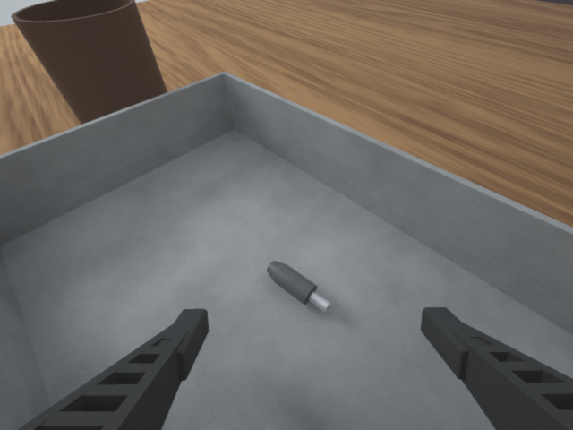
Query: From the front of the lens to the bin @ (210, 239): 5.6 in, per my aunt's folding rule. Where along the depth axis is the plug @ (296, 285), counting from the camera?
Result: approx. 4.5 in
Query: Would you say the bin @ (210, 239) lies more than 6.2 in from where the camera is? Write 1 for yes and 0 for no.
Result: 0
